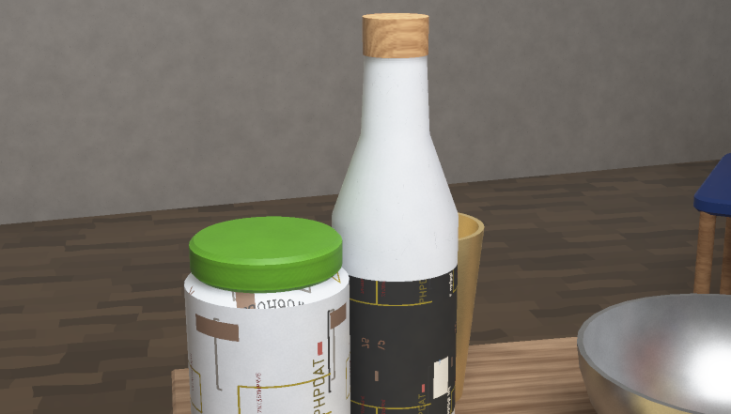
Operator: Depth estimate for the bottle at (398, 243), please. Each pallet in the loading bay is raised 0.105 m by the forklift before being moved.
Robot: Approximately 0.475 m.
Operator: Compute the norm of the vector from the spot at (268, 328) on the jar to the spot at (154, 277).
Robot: Approximately 2.479 m.
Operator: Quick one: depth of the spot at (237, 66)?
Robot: Approximately 3.462 m.
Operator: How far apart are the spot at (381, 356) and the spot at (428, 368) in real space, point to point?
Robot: Approximately 0.024 m.
